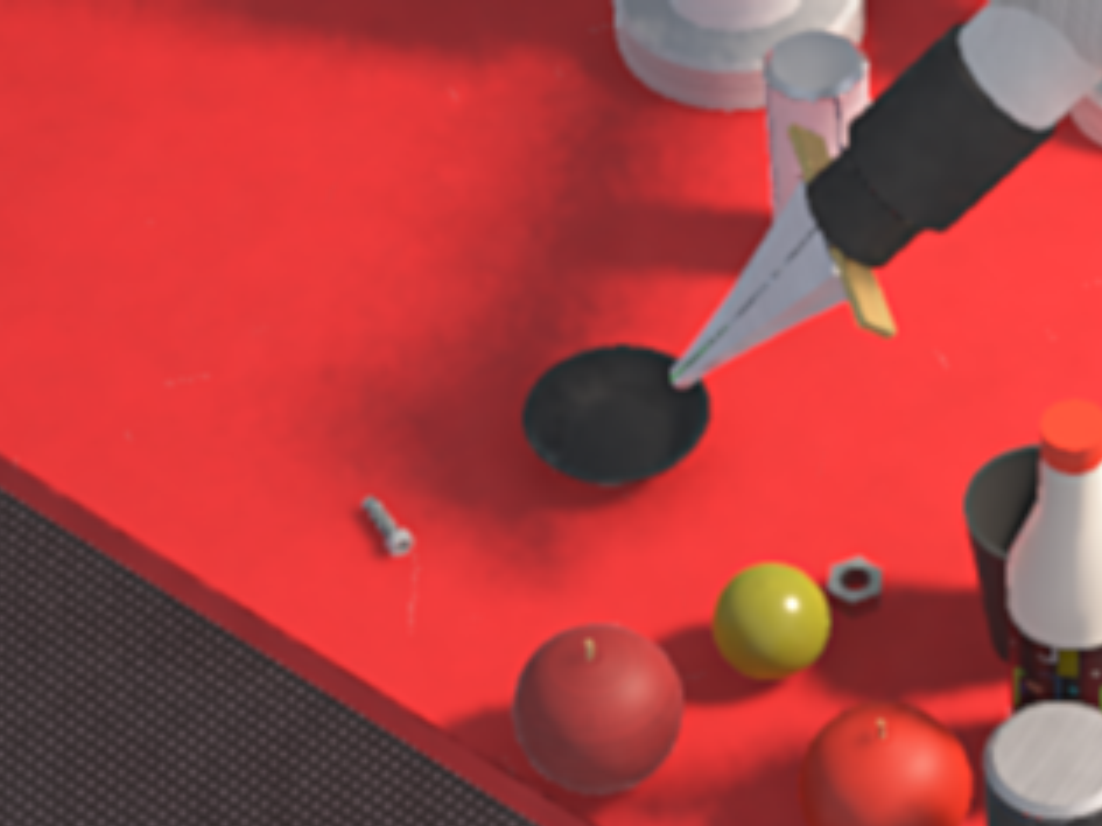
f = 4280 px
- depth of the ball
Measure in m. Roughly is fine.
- 2.1 m
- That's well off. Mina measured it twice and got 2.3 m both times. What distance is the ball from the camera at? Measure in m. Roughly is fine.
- 2.3 m
